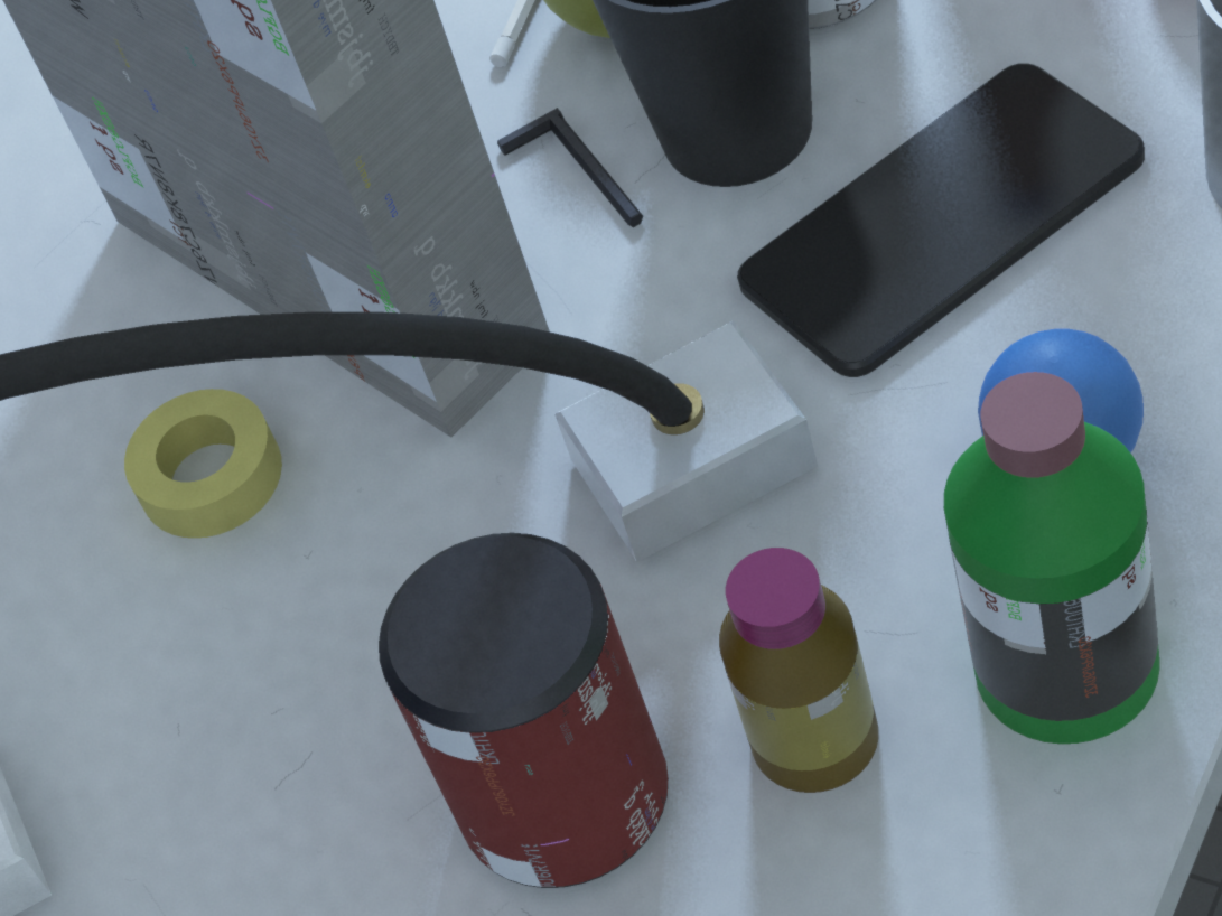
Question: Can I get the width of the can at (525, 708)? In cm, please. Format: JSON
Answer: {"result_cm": 7.2}

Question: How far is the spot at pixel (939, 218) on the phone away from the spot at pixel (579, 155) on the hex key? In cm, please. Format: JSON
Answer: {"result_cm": 15.5}

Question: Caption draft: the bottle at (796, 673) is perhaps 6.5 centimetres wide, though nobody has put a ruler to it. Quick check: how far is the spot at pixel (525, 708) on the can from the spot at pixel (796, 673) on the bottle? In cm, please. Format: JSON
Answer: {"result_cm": 9.2}

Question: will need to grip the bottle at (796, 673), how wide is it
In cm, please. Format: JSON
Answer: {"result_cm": 4.3}

